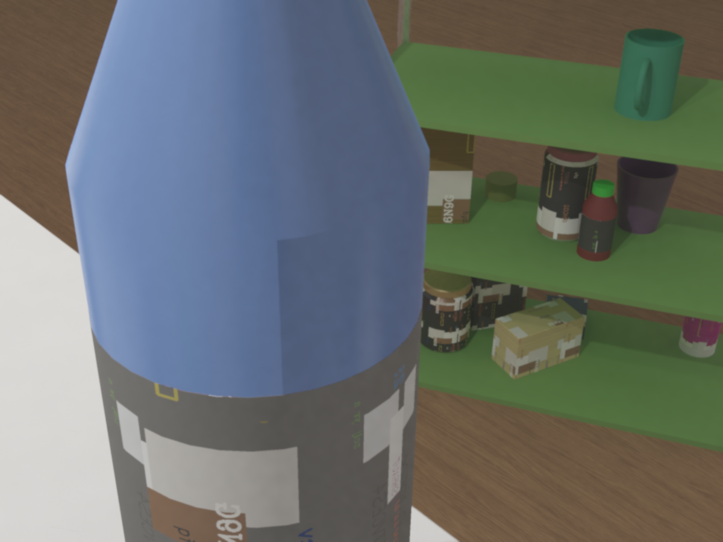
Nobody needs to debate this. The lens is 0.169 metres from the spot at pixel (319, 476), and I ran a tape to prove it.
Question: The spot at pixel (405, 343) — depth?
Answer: 0.171 metres

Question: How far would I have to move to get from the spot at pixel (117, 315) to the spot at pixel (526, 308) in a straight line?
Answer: 1.236 metres

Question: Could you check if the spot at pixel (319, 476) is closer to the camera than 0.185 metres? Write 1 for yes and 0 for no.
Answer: 1

